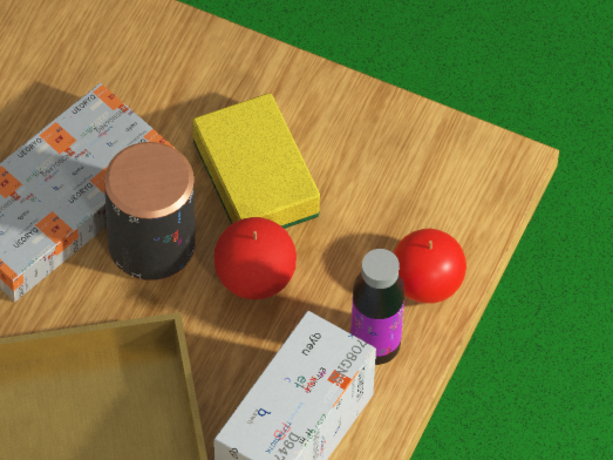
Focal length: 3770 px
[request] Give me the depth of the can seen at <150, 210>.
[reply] 10.2 ft.
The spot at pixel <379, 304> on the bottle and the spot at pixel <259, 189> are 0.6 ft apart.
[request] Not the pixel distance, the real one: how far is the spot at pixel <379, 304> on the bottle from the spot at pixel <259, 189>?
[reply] 0.6 ft.
